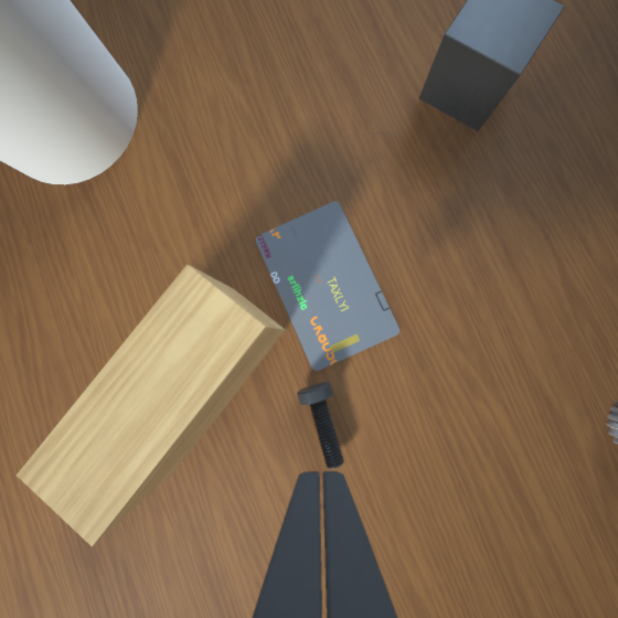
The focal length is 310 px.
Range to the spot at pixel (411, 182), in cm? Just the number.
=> 18.3
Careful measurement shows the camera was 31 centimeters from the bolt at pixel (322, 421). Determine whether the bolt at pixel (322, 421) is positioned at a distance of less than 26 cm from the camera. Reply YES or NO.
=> NO
